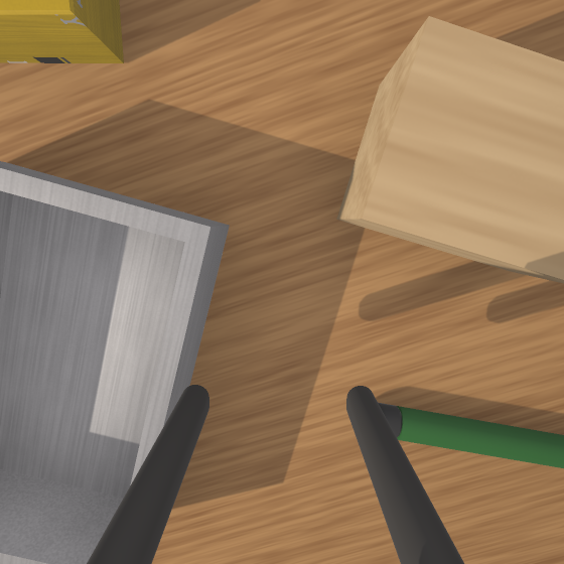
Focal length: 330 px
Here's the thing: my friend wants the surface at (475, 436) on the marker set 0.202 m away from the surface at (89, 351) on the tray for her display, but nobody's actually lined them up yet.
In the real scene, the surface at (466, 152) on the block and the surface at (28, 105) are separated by 0.169 m, point to point.
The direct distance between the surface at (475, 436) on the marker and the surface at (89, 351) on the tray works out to 0.182 m.
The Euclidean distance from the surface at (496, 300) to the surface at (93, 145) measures 0.192 m.
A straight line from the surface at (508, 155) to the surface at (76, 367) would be 0.19 m long.
